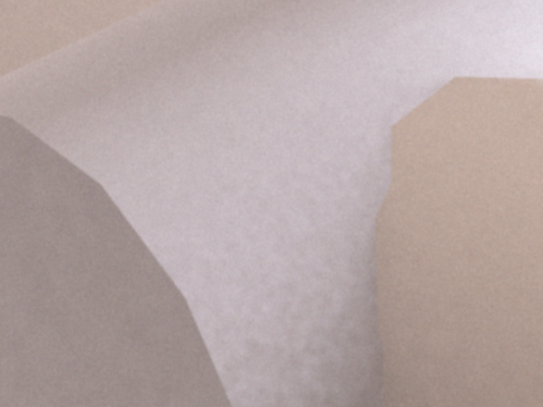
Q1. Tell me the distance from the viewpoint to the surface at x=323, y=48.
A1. approximately 44.5 cm

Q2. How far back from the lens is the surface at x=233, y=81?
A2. approximately 43.6 cm

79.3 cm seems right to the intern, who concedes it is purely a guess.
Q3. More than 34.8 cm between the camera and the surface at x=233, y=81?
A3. yes

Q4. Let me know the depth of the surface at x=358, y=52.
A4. approximately 44.4 cm

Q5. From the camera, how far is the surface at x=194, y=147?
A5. approximately 42.2 cm

